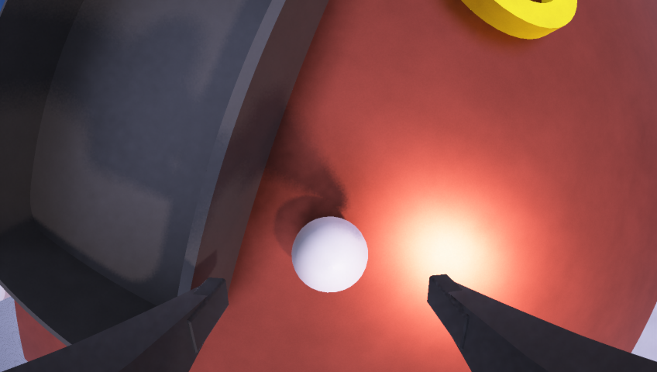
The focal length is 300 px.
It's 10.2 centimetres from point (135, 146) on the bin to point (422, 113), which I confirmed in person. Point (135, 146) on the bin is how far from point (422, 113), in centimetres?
Straight line: 10.2 centimetres.
